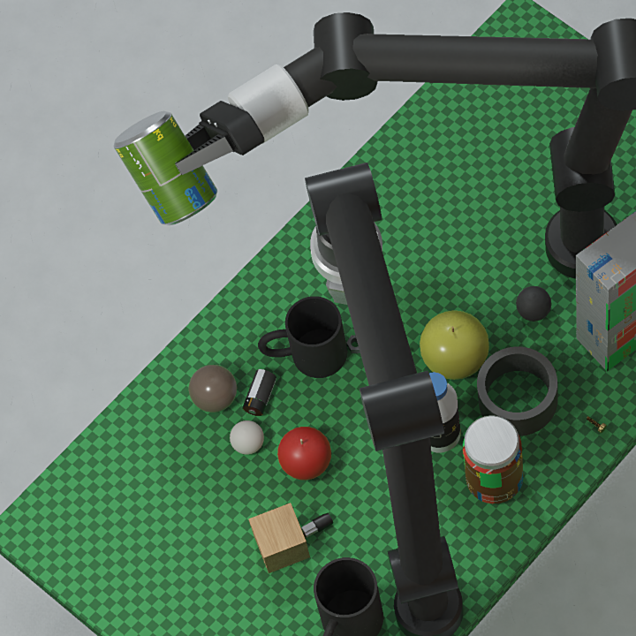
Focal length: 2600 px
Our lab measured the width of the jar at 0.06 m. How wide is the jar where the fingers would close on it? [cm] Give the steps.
Physical size ≈ 6.0 cm, as given
So the width is 6.0 cm.
